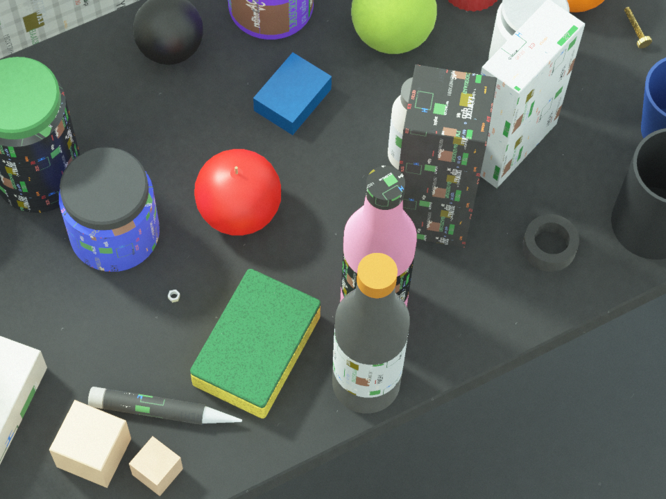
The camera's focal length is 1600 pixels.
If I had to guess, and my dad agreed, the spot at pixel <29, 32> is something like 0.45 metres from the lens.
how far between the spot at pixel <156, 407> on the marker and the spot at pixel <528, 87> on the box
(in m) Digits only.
0.42
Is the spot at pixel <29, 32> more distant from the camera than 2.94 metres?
no
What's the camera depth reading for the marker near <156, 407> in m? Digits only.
1.38
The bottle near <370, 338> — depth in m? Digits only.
1.26
